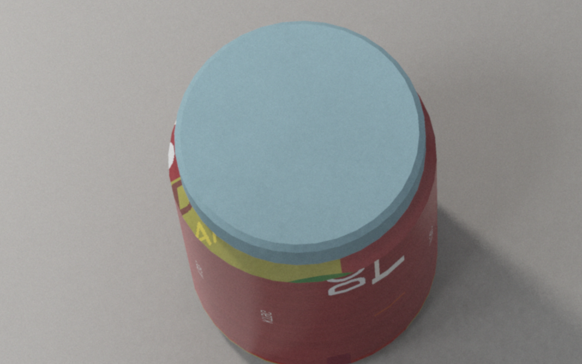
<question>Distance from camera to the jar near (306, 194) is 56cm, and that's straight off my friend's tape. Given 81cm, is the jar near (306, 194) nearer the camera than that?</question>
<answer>Yes</answer>
